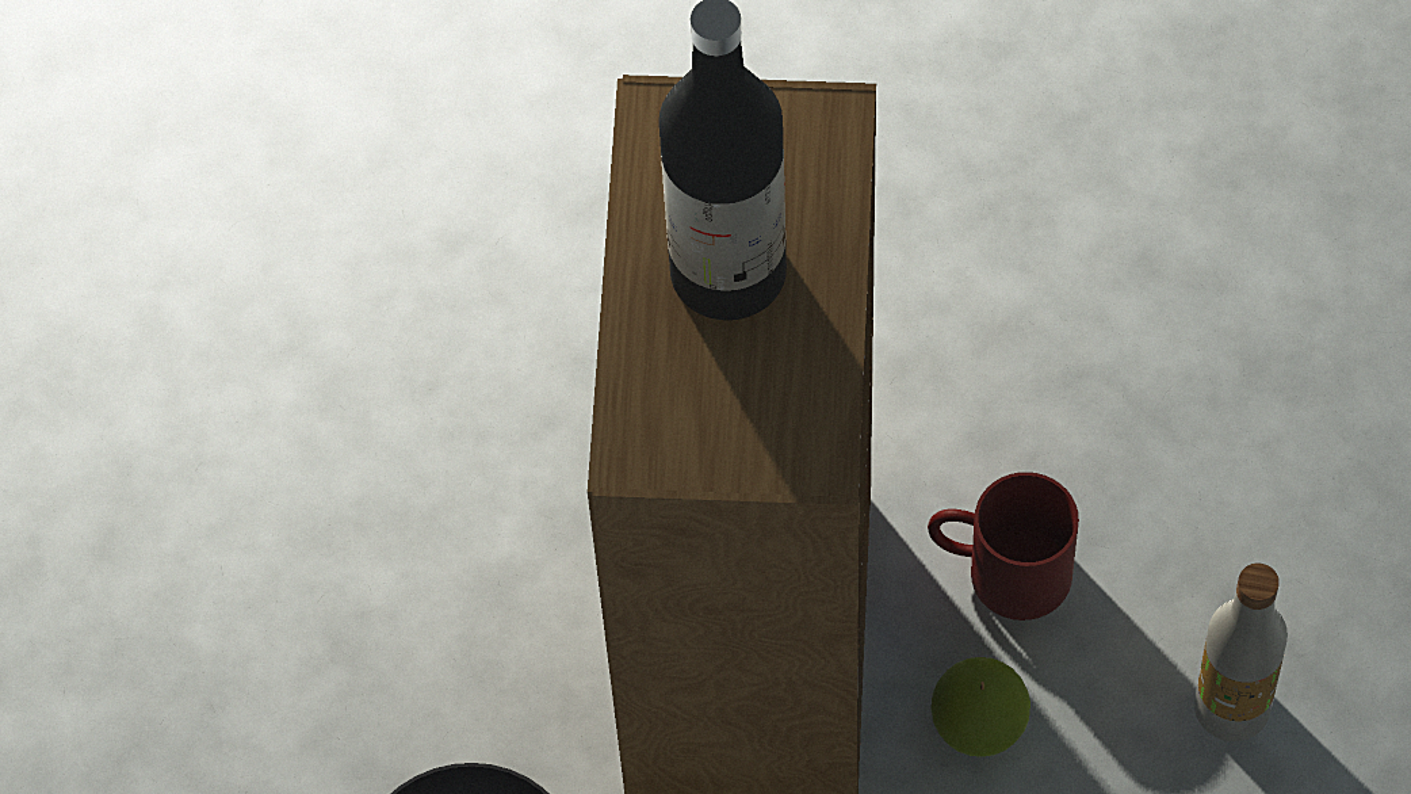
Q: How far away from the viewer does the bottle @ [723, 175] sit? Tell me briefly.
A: 8.4 feet.
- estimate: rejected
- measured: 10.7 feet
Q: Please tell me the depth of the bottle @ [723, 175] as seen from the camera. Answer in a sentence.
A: That's 10.7 feet.
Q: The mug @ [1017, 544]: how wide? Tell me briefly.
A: 0.4 feet
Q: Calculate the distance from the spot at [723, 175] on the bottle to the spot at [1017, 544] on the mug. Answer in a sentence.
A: I get 3.5 feet.
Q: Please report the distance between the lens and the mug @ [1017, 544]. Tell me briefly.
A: 14 feet from the camera.
